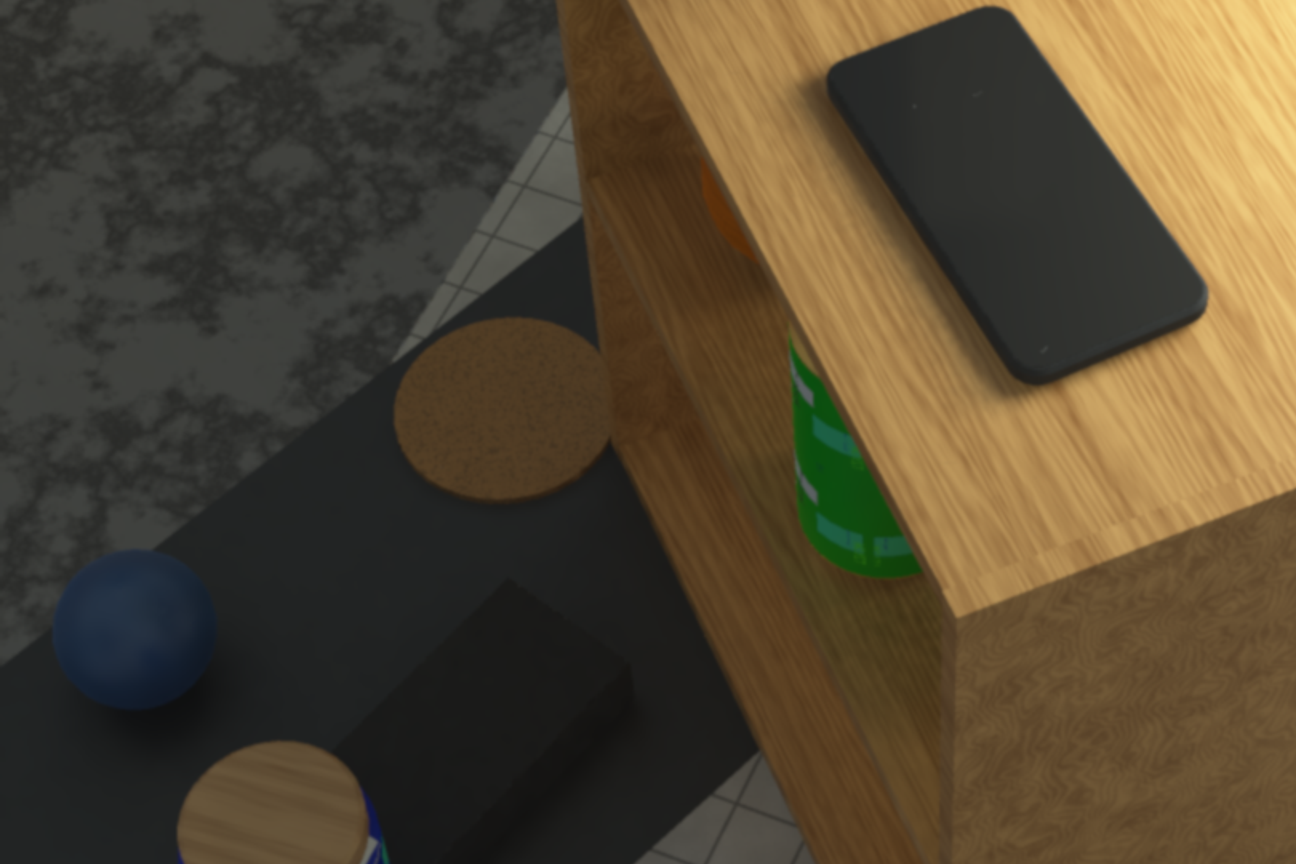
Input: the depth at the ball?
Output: roughly 135.7cm
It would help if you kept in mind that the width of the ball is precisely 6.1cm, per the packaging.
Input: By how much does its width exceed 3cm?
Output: 3.1cm
